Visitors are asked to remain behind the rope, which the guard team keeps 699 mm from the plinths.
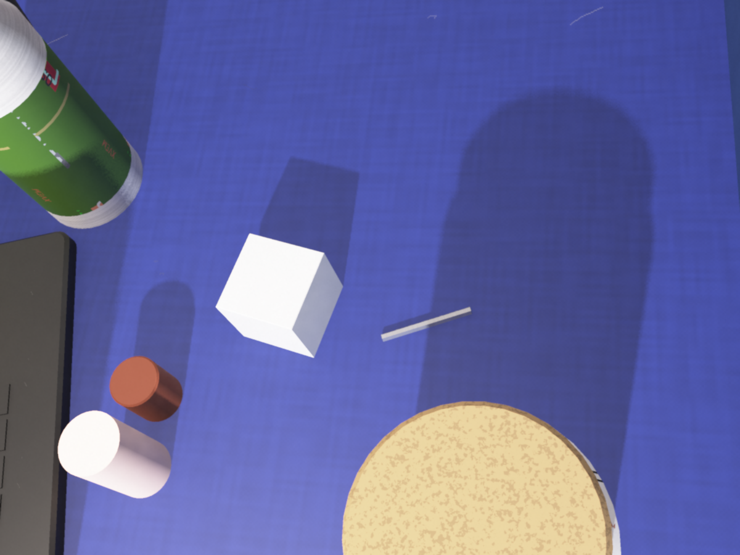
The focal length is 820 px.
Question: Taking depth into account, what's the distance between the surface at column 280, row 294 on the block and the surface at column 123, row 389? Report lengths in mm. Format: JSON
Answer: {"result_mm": 89}

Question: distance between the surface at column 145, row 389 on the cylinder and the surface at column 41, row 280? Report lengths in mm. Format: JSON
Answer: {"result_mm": 109}

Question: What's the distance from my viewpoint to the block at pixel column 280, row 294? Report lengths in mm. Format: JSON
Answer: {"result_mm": 386}

